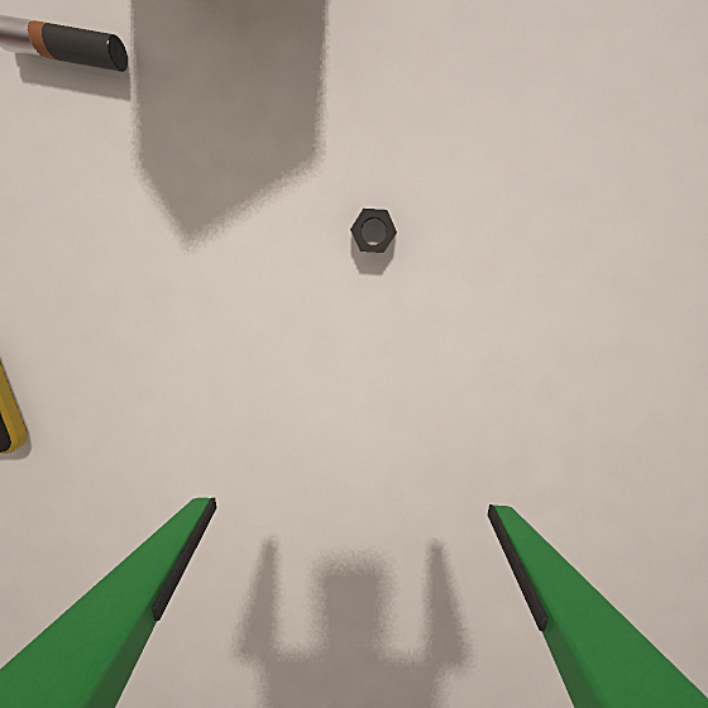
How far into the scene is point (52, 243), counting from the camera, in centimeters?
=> 15 centimeters
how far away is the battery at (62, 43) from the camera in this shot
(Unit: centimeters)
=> 12 centimeters
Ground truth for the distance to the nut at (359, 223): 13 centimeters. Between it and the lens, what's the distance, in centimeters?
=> 13 centimeters
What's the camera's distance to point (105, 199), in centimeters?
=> 14 centimeters
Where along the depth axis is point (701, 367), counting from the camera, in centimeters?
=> 14 centimeters
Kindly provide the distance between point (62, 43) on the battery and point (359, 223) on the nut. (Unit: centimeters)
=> 12 centimeters
